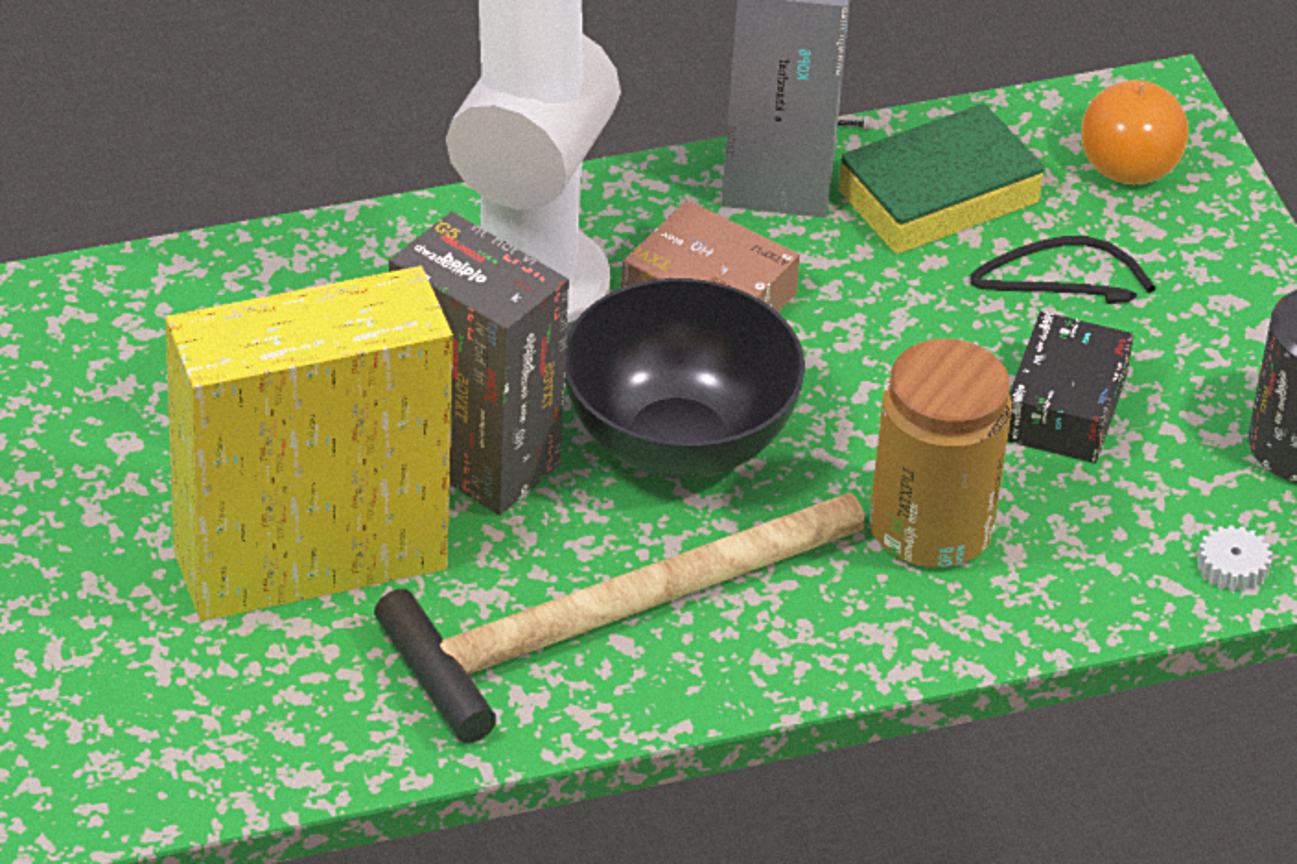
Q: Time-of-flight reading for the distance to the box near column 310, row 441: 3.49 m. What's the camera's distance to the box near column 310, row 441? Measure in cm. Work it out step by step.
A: Distance from the camera ≈ 349.0 cm (as stated)
There's nothing to calculate: the depth is 349.0 cm.
